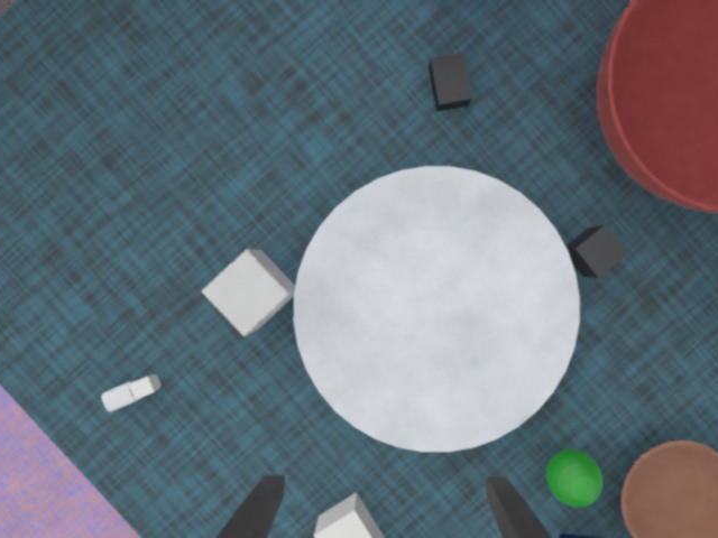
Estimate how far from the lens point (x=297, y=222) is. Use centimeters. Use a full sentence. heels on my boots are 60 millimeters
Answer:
Point (x=297, y=222) sits 40.9 cm from the camera.
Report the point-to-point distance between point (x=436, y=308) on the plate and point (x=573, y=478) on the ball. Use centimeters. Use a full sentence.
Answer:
The segment joining point (x=436, y=308) on the plate and point (x=573, y=478) on the ball has a length of 16.8 cm.
